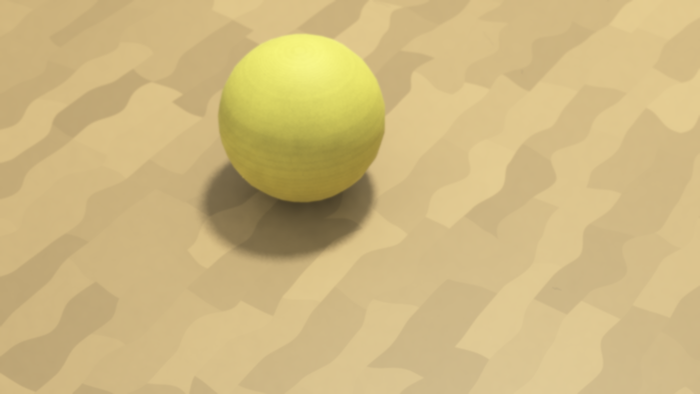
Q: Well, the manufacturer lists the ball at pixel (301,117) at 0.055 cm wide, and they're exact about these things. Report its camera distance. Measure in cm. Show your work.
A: 0.055 cm can't be right, so I'll go by the picture.
Actual span ~ 5.5 cm
Endpoints: (218, 118), (384, 118)
Span in pixels = 384 - 218 = 166 px
Focal length ~ 1530 px
Depth = focal length * actual span / span in pixels = 1530 * 5.5 / 166 = 50.7 cm
